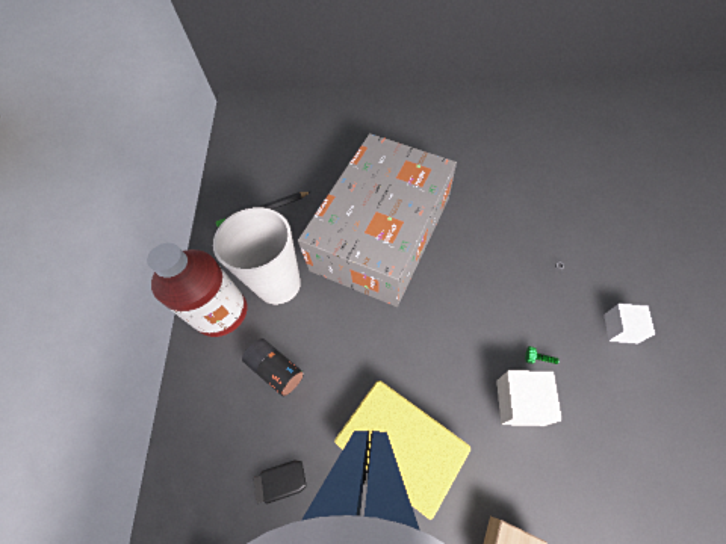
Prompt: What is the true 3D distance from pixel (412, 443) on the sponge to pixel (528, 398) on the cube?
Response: 12 centimeters

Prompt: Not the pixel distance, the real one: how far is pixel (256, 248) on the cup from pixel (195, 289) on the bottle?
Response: 10 centimeters

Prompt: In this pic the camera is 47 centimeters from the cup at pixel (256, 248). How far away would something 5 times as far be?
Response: 235 centimeters

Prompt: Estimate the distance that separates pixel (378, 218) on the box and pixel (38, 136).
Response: 193 centimeters

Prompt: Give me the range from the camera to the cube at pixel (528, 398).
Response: 37 centimeters

